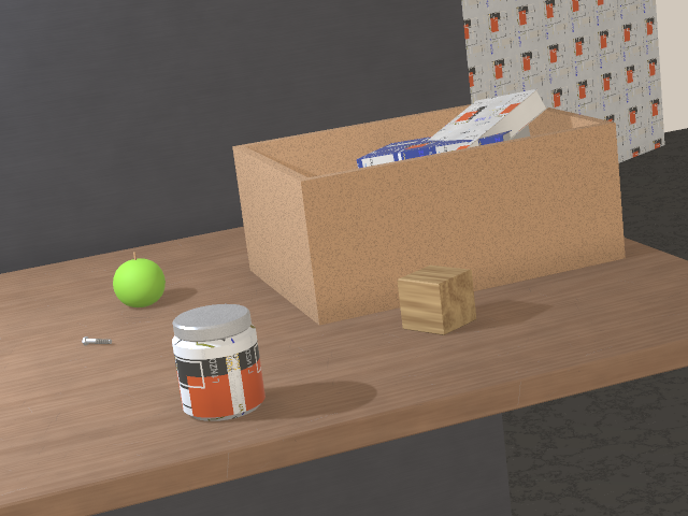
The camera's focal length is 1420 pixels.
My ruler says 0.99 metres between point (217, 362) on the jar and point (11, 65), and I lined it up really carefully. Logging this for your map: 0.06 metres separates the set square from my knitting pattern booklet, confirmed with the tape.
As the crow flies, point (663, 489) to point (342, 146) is 1.86 metres.
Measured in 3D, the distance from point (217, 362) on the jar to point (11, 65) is 0.99 metres.
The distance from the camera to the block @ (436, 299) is 1.83 metres.
